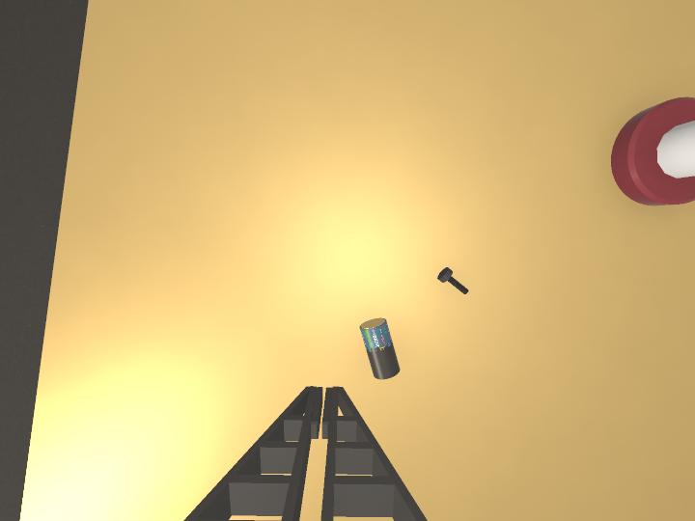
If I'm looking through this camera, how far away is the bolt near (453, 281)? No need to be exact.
29 cm
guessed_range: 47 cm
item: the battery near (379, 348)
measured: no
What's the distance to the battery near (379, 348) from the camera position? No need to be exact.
28 cm
